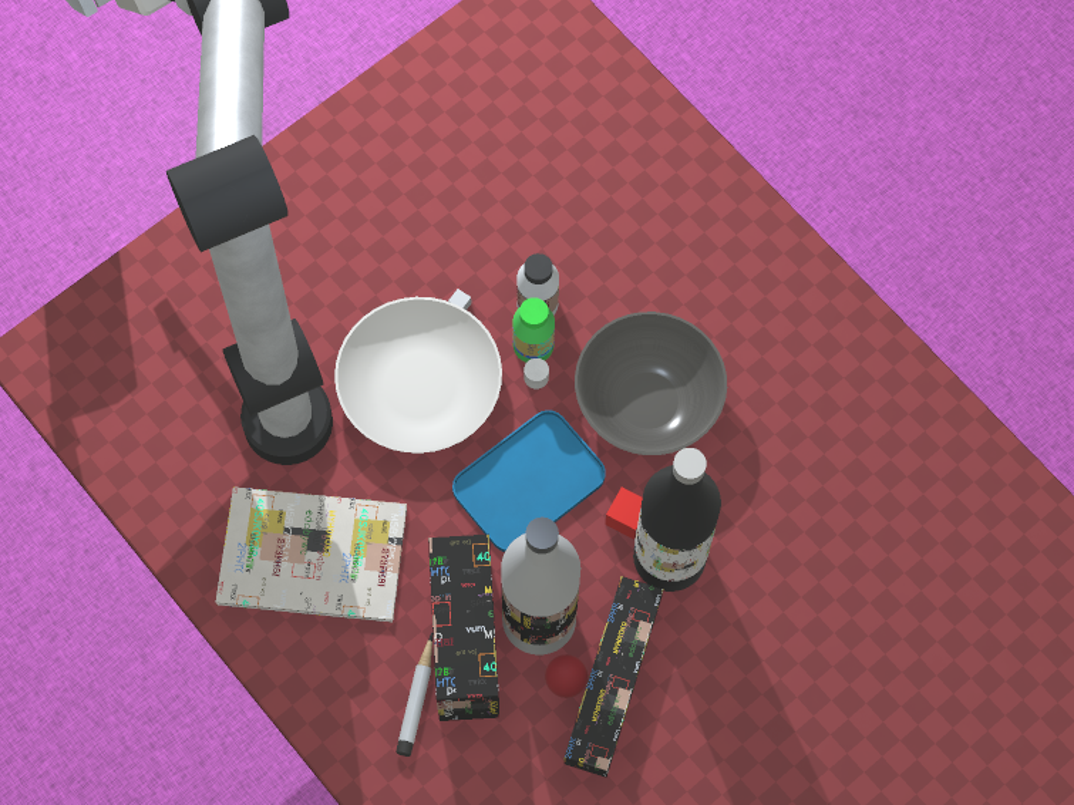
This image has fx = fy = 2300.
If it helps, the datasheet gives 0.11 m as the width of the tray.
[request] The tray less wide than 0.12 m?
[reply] Yes
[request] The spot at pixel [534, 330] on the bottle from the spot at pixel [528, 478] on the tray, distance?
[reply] 0.12 m
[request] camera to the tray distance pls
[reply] 1.85 m from the camera.
